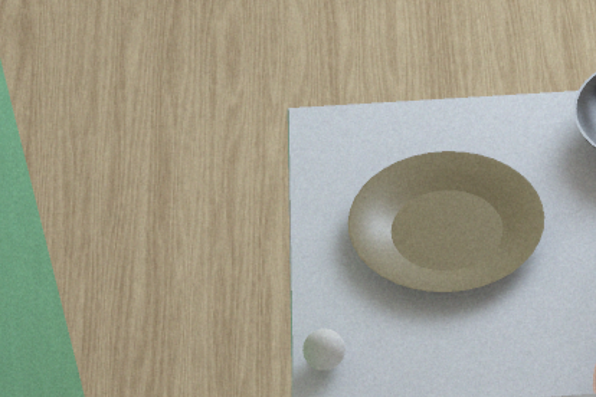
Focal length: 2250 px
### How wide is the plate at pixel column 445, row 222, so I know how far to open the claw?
21 cm

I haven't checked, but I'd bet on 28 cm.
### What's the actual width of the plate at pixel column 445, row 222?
21 cm

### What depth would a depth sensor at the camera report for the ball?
227 cm

